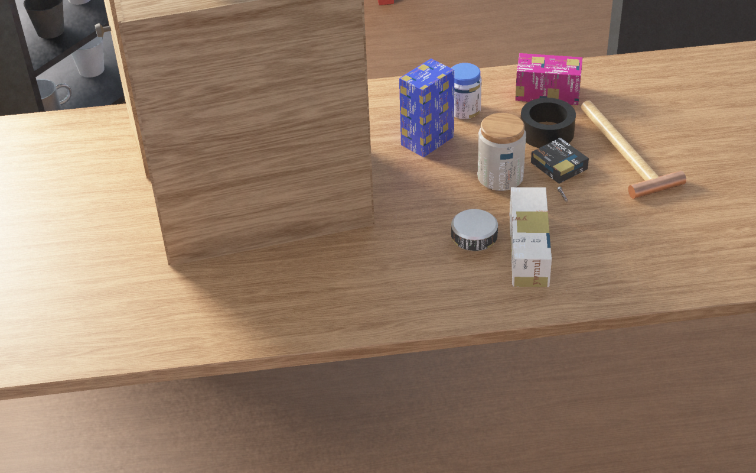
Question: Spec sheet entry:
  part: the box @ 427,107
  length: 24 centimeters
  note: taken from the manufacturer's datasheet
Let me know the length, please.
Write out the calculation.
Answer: Physical size = 24.0 cm (your figure)
There's nothing to calculate: the length is 24.0 cm.
